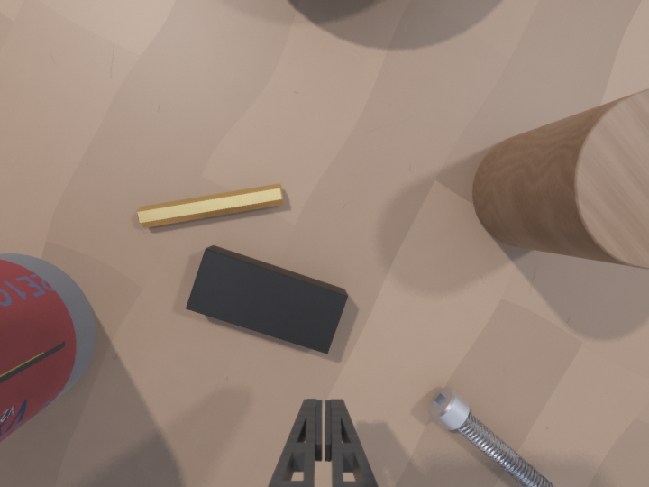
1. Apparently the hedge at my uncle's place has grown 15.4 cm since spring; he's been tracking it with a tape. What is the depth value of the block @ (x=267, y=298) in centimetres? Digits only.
15.9
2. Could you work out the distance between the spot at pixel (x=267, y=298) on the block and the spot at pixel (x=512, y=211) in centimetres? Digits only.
10
